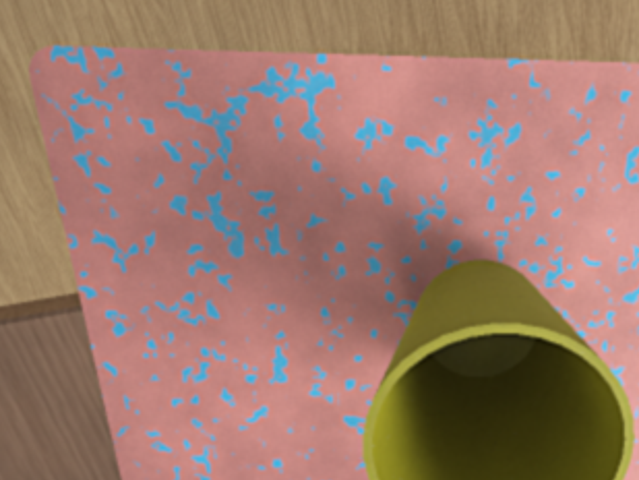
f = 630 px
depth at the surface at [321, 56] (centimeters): 27
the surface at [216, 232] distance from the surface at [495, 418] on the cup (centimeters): 14.6
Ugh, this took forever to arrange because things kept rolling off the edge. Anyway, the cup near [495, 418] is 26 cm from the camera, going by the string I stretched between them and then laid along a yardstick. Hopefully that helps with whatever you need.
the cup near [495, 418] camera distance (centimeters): 26
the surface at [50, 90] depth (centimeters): 29.6
